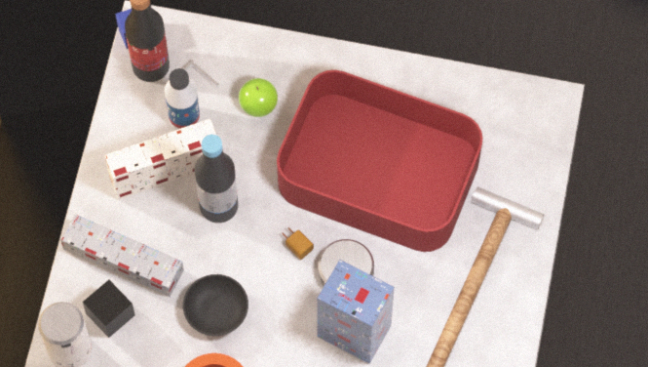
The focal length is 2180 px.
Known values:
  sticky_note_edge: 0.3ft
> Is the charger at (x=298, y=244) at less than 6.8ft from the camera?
No.
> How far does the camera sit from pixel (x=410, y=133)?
Roughly 11.1ft.
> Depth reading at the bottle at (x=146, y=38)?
It's 10.8ft away.
